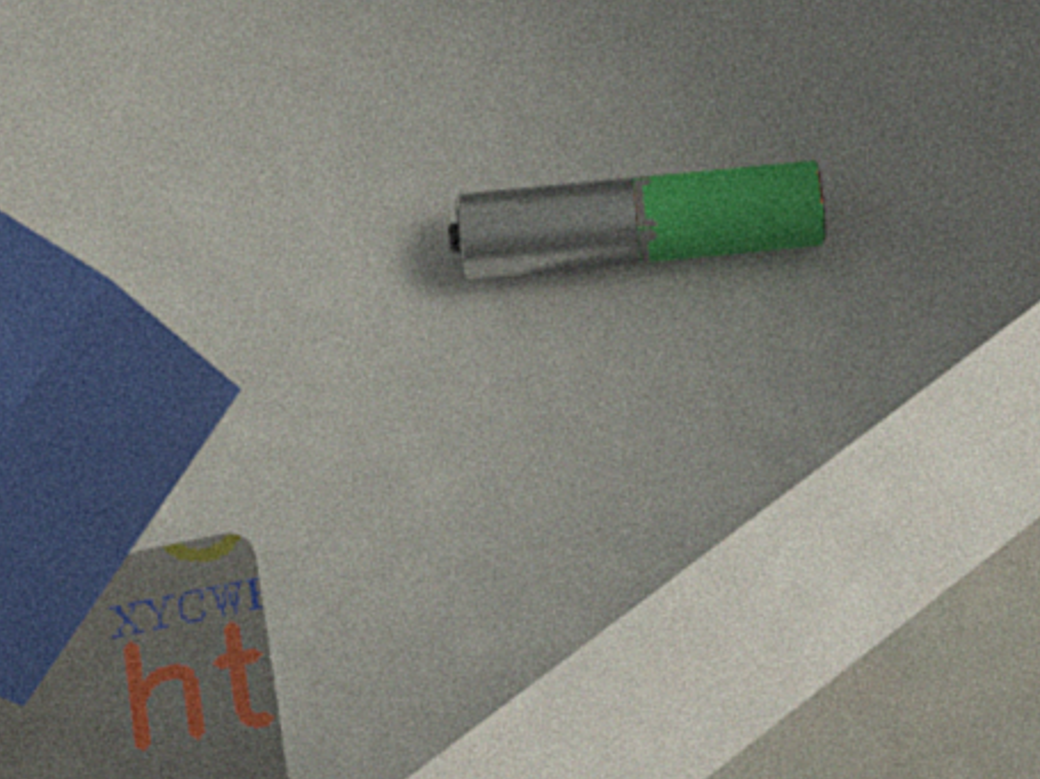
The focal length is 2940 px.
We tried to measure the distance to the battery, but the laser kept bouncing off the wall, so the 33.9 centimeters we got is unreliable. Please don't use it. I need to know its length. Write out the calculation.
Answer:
Depth ≈ 35.3 cm
Edges: (449, 238), (824, 202)
Apparent span = √((824 − 449)² + (238 − 202)²) = 377 px
Physical span = depth × apparent span ÷ focal length = 35.3 × 377 ÷ 2940 = 4.5 cm
